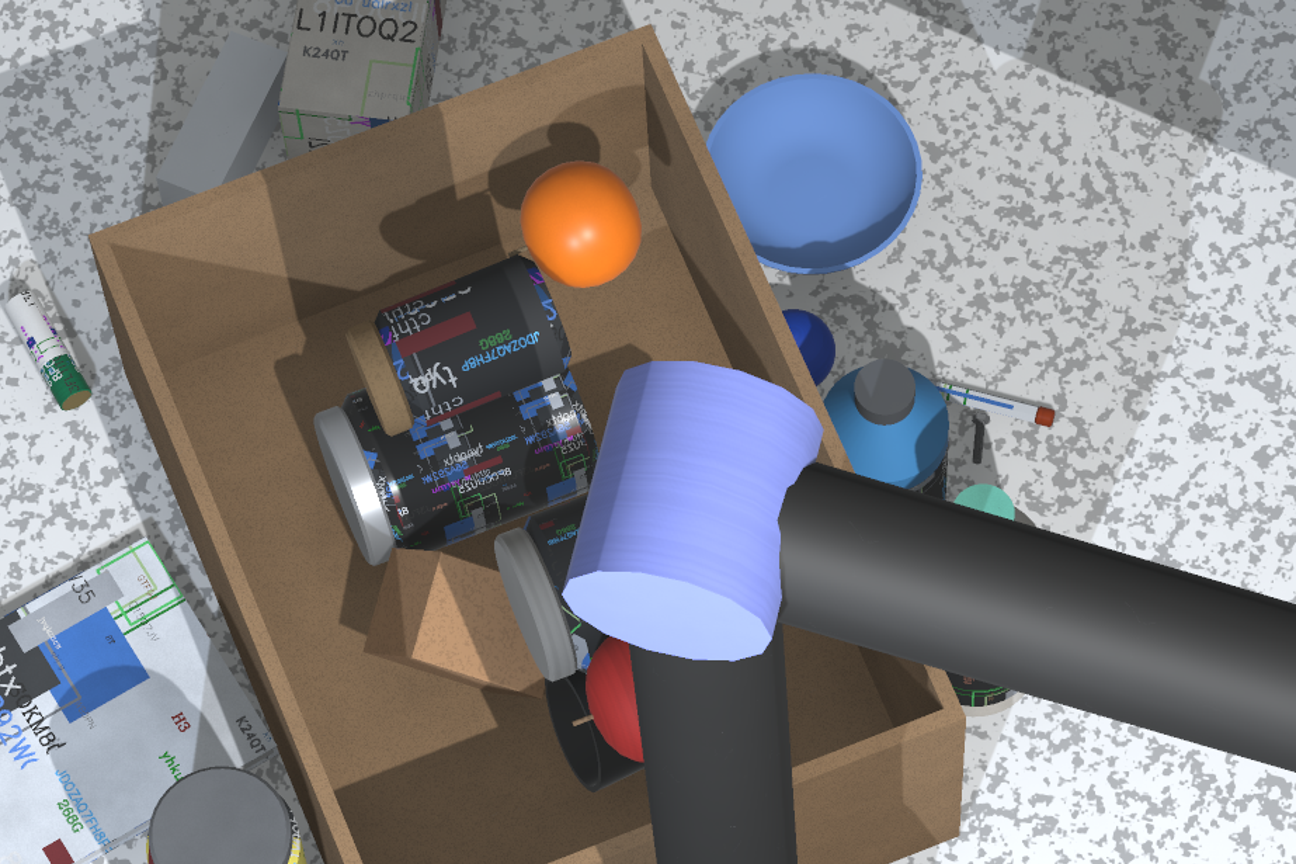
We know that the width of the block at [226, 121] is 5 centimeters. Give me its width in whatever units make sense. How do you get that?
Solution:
Physical size ≈ 5.0 cm (your figure)
There's nothing to calculate: the width is 5.0 cm.
